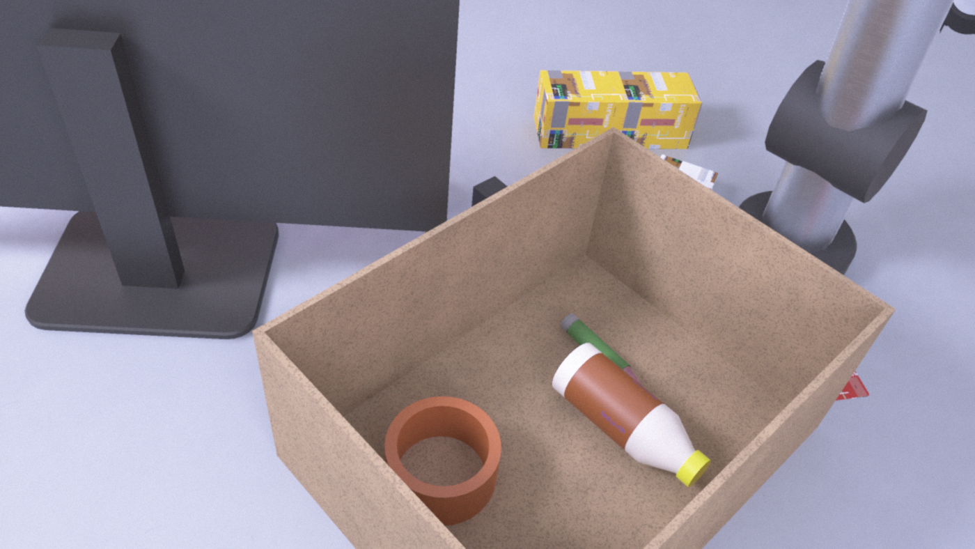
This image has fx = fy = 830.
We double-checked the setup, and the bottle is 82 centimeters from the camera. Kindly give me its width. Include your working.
Depth ≈ 82.0 cm (your figure)
Endpoints: (613, 440), (652, 394)
Size in pixels = √((652 − 613)² + (440 − 394)²) = 60 px
Actual size = depth × size in pixels / focal length = 82.0 × 60 / 830 = 5.9 cm
